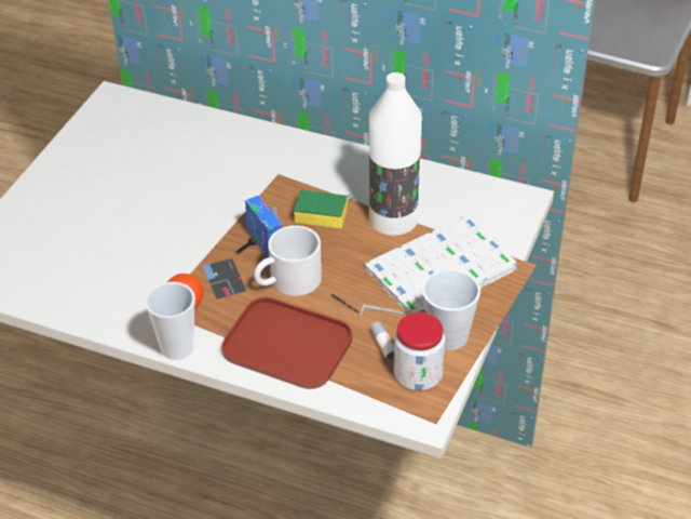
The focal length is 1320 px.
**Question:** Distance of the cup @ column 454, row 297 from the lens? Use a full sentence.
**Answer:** The cup @ column 454, row 297 has a depth from the camera of 2.16 m.

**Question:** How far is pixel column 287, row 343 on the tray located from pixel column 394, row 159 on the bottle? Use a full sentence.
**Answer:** The vector from pixel column 287, row 343 on the tray to pixel column 394, row 159 on the bottle has a length of 0.36 m.

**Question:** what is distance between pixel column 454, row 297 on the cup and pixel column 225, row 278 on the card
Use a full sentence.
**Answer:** A string stretched from pixel column 454, row 297 on the cup to pixel column 225, row 278 on the card would measure 0.4 m.

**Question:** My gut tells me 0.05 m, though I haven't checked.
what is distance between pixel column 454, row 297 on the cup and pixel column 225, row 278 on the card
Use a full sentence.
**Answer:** The direct distance between pixel column 454, row 297 on the cup and pixel column 225, row 278 on the card works out to 0.4 m.

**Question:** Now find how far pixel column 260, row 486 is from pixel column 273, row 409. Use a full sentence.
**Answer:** The 3D distance between pixel column 273, row 409 and pixel column 260, row 486 comes to 0.23 m.

